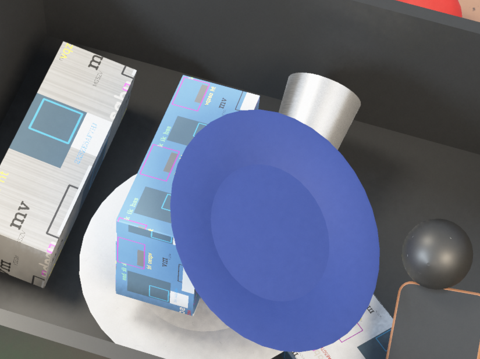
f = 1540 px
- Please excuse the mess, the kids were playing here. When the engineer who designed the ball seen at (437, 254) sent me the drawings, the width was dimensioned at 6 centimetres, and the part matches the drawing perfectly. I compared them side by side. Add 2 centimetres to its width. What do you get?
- 8 centimetres.
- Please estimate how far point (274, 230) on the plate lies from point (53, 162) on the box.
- 26 centimetres.
